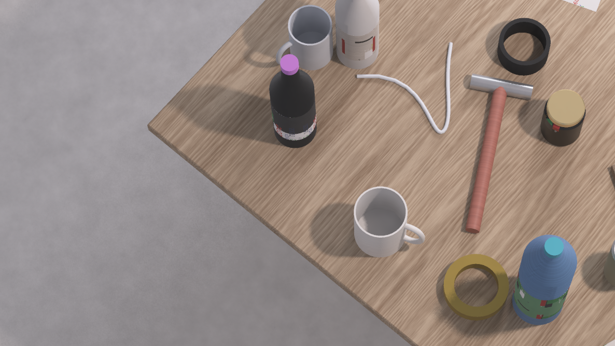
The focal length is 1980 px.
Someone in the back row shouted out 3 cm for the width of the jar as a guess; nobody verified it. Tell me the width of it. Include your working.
Depth ≈ 340.6 cm
Edges: (543, 112), (582, 123)
Apparent size = √((582 − 543)² + (123 − 112)²) = 41 px
Real size = depth × apparent size ÷ focal length = 340.6 × 41 ÷ 1980 = 7.1 cm
